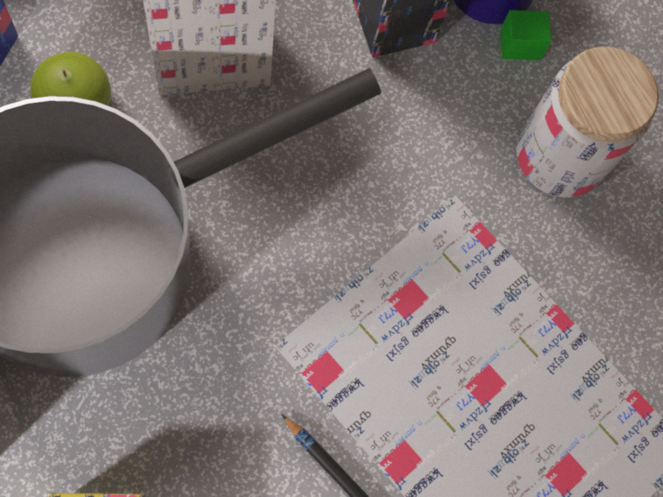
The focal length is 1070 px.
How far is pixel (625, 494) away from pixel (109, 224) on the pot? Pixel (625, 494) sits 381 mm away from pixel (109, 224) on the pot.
381 mm
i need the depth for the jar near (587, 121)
roughly 645 mm
